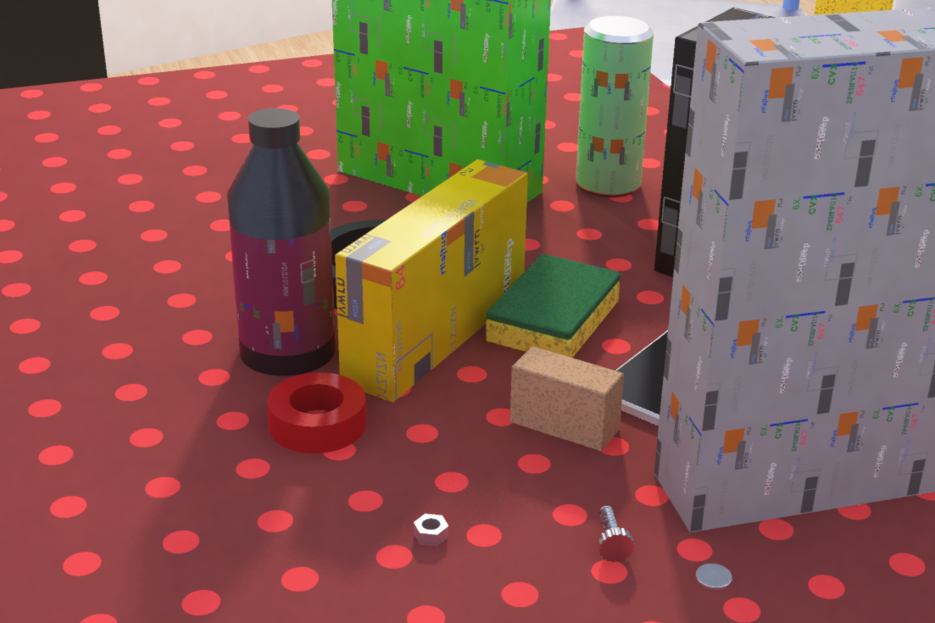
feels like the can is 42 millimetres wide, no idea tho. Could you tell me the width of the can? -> 52 millimetres
